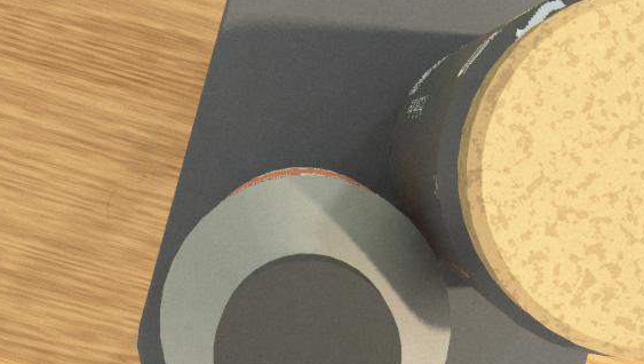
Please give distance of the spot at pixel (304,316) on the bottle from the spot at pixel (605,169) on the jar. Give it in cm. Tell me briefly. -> It's about 5.2 centimeters.
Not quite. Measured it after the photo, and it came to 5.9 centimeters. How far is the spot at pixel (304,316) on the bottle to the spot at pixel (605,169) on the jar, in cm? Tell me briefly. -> Straight line: 5.9 centimeters.
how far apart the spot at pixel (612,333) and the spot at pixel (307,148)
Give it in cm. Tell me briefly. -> 16.4 centimeters
